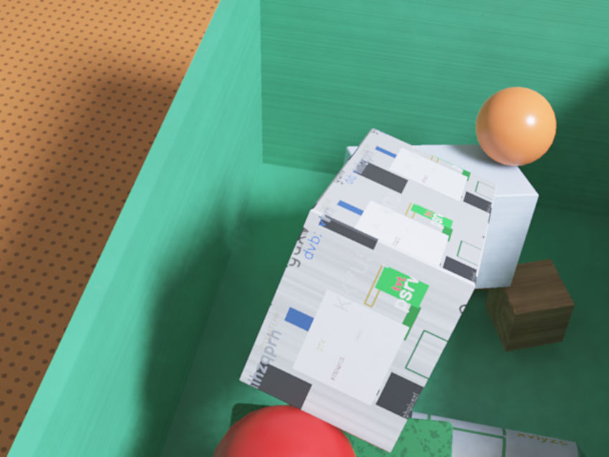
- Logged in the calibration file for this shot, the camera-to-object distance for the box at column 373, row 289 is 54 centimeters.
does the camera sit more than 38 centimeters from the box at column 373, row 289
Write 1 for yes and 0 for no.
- 1
